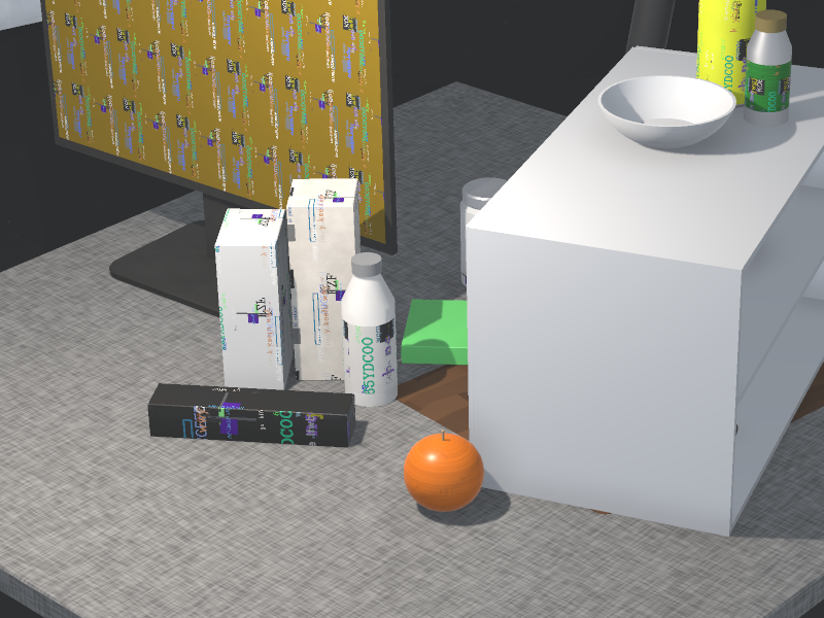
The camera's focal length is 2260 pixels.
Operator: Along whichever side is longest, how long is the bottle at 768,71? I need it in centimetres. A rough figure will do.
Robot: roughly 11 cm
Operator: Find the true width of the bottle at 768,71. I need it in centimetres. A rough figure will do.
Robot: roughly 4 cm
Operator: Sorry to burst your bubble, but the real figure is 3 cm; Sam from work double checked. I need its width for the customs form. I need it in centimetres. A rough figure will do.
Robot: 3 cm
